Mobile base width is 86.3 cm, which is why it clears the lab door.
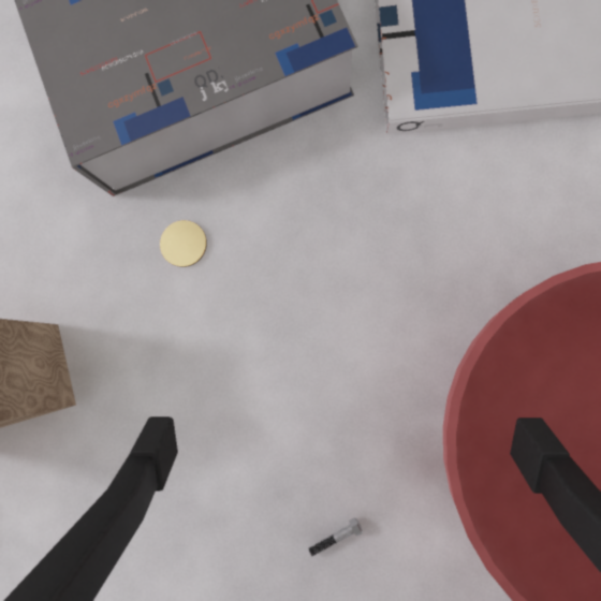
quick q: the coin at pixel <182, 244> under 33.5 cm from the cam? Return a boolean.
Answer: True
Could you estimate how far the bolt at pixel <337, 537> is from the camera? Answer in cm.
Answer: 19 cm.
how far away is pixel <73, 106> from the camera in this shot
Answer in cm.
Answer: 18.7 cm.
